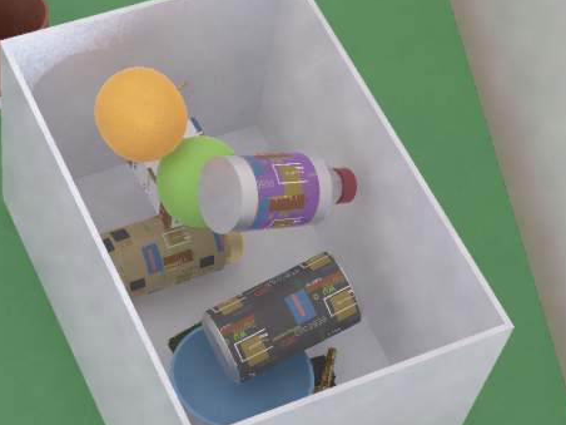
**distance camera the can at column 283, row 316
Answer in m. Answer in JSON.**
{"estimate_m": 1.243}

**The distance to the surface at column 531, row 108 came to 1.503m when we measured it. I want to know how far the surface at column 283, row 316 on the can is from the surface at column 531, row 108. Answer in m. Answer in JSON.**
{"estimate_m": 0.399}

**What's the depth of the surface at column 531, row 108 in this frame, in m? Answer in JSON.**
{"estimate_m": 1.503}

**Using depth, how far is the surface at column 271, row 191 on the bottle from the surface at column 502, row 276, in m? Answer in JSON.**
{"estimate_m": 0.322}

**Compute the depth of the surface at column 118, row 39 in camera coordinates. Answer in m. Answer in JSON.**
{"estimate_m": 1.281}

